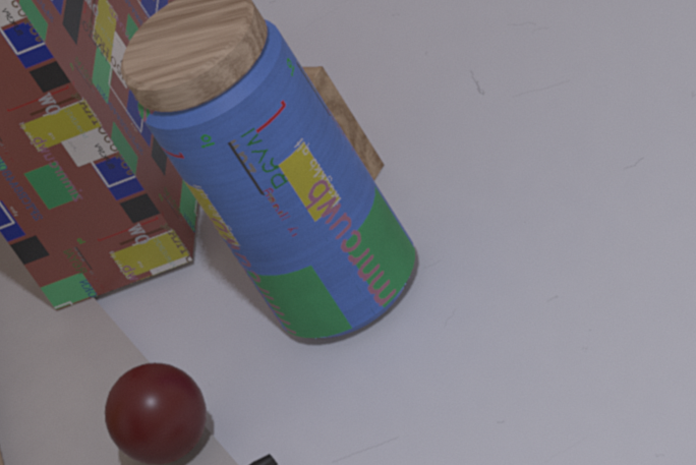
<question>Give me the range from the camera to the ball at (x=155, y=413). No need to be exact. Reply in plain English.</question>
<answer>The depth of the ball at (x=155, y=413) is 147cm.</answer>
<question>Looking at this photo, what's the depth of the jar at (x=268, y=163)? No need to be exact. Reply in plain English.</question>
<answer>Measured from the camera, the jar at (x=268, y=163) is 145cm away.</answer>
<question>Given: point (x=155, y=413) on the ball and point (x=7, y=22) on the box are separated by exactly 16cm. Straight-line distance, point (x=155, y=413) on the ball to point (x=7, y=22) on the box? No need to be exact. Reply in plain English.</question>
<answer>Straight-line distance, point (x=155, y=413) on the ball to point (x=7, y=22) on the box: 16cm.</answer>
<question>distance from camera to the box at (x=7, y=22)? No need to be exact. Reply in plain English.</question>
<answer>The box at (x=7, y=22) has a depth from the camera of 141cm.</answer>
